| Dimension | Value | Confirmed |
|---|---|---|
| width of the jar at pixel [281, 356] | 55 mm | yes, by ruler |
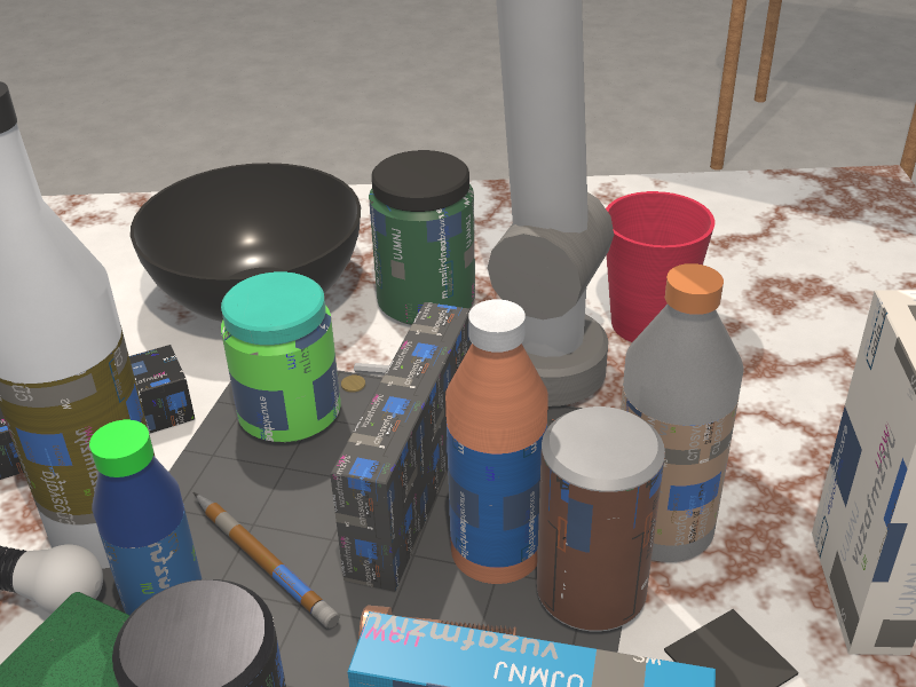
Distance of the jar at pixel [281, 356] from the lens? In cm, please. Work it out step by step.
Actual size = 5.5 cm (given)
Edges: (227, 367), (333, 347)
Size in pixels = √((333 - 227)² + (367 - 347)²) = 108 px
Focal length ≈ 1070 px
Distance = focal length · actual size / size in pixels = 1070 · 5.5 / 108 = 54.5 cm
